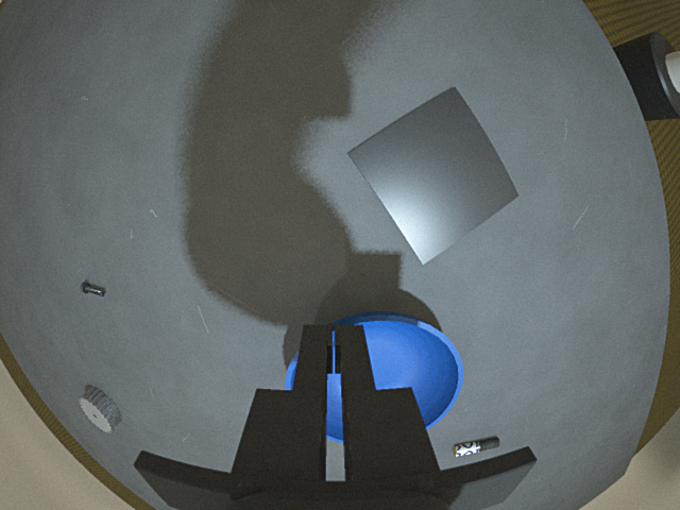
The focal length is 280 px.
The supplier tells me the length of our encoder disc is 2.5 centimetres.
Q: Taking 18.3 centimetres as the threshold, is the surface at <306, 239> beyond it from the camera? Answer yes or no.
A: no
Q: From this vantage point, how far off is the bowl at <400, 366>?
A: 16.7 centimetres
